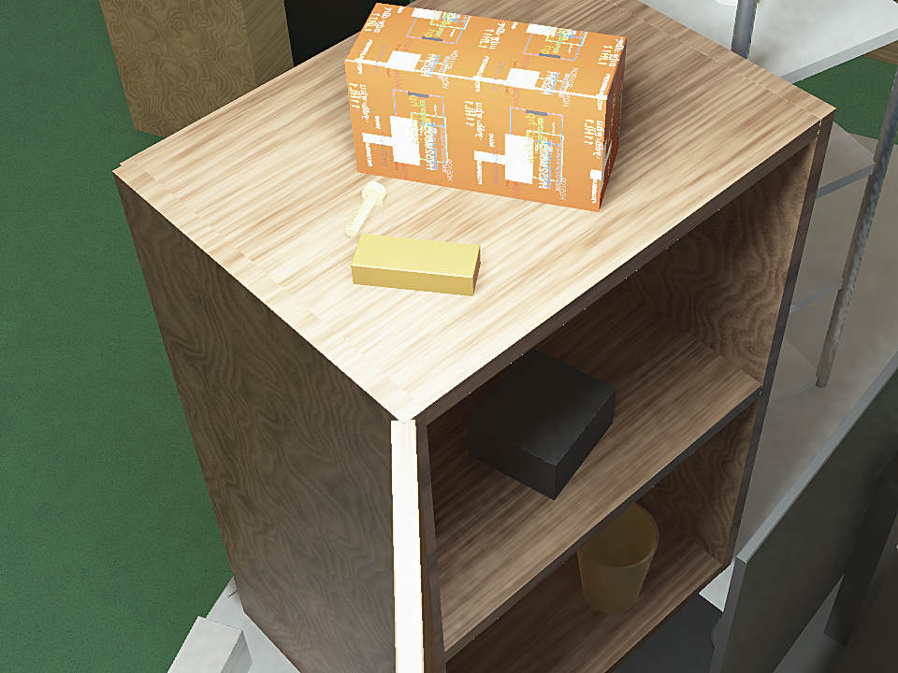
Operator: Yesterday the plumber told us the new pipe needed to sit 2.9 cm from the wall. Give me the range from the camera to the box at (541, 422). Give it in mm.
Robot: 1073
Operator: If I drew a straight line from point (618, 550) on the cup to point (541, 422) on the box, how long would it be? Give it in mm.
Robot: 333
